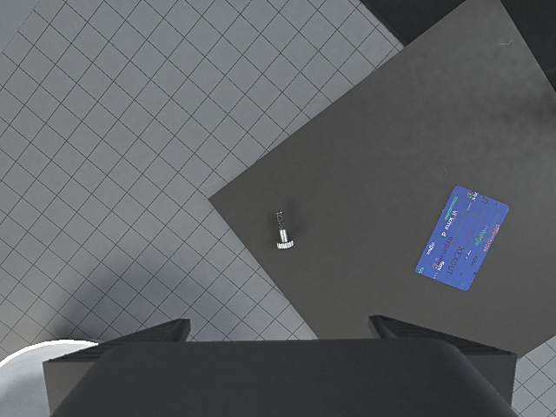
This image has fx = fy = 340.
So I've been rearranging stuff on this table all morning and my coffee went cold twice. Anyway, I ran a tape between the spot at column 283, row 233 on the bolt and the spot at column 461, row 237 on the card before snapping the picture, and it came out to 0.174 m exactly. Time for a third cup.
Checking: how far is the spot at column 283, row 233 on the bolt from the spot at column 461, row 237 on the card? 0.174 m.
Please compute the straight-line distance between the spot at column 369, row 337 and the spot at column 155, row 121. Approx. 0.301 m.
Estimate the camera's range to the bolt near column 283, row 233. Approx. 0.326 m.
